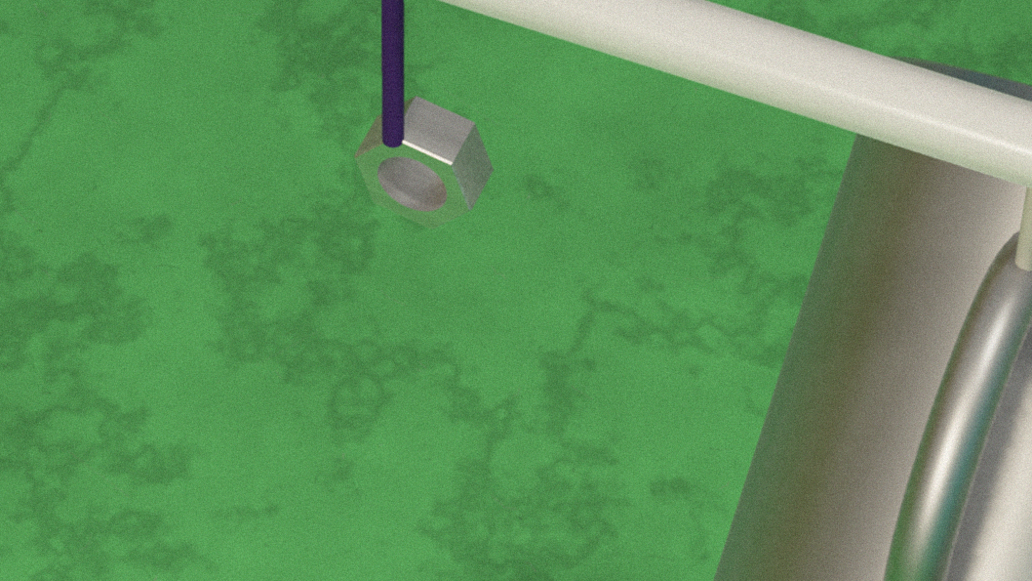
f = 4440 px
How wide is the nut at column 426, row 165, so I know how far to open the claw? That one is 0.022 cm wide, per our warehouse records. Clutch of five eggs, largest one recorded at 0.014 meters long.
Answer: That 0.022 cm doesn't fit this picture. I'd estimate 0.022 meters.
